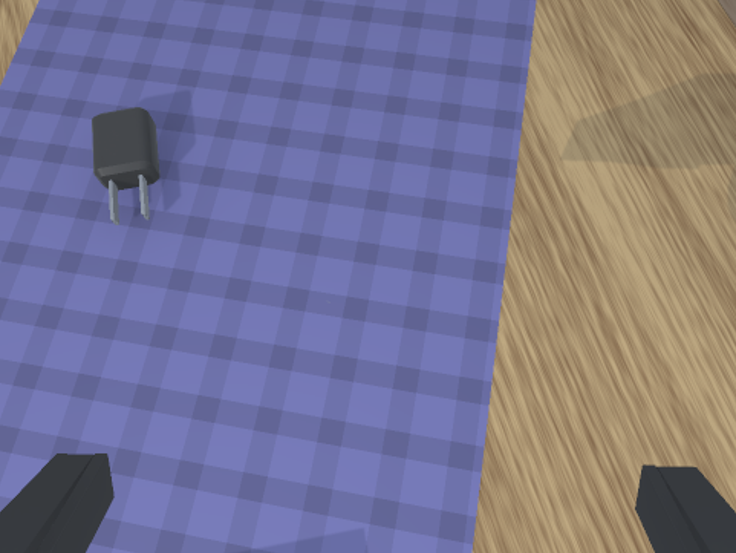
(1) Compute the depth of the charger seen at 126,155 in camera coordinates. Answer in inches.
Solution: around 11.7 in
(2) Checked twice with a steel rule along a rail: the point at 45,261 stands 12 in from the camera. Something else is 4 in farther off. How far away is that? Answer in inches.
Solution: 16 in
